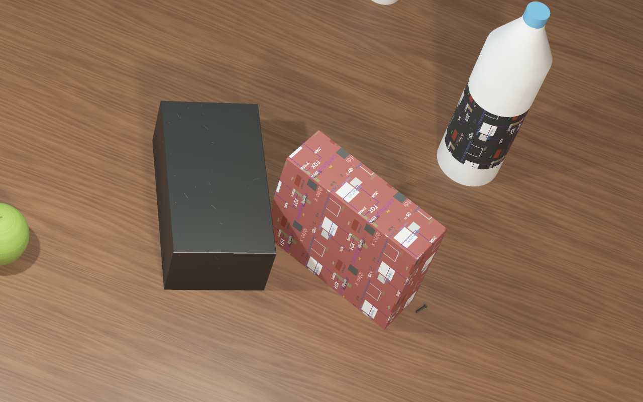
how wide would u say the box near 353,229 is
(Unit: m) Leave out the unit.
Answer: 0.22
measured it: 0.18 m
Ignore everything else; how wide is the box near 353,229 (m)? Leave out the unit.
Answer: 0.18
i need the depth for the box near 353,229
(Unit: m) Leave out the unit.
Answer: 1.63
